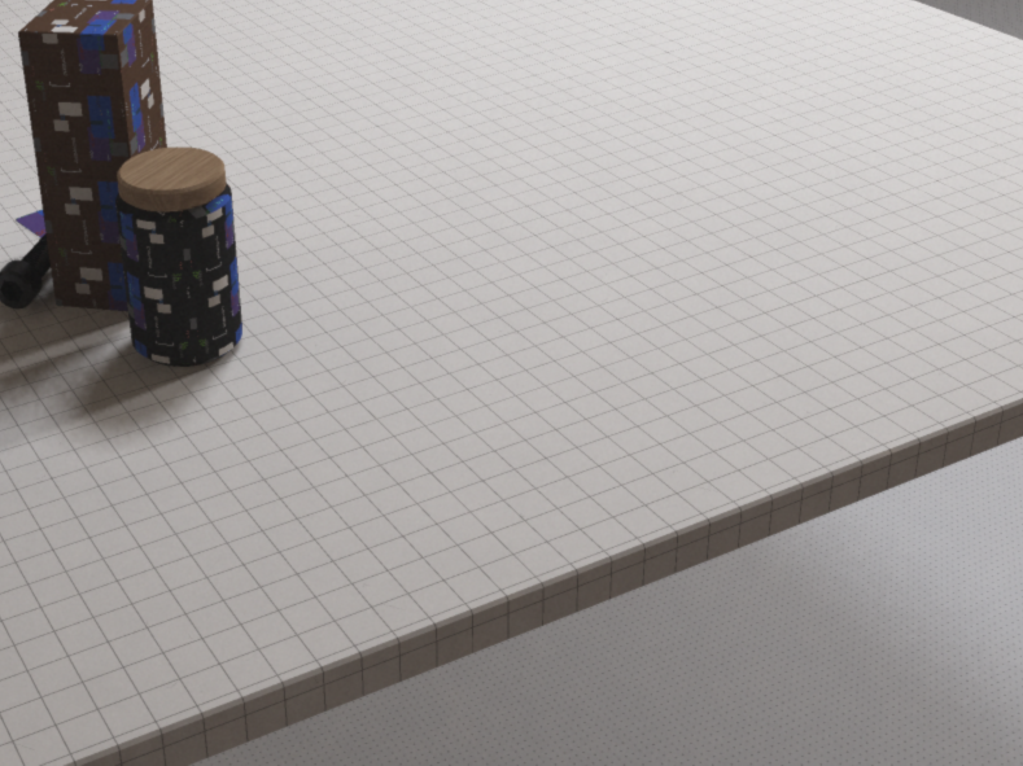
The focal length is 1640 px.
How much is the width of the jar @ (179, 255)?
0.073 m
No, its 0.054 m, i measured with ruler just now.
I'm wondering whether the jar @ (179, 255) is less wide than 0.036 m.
no
